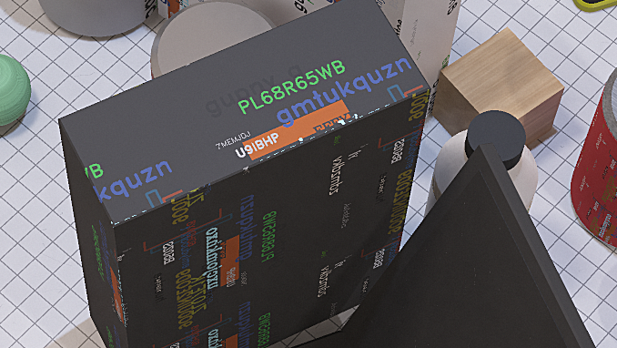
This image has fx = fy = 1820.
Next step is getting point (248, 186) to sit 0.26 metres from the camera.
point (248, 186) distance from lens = 0.83 metres
